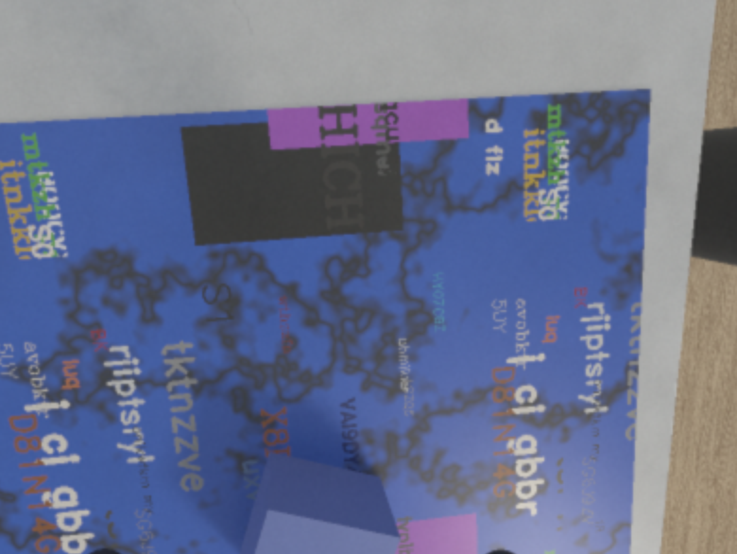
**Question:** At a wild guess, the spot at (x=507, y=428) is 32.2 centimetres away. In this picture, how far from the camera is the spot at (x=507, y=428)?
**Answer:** about 27.2 centimetres

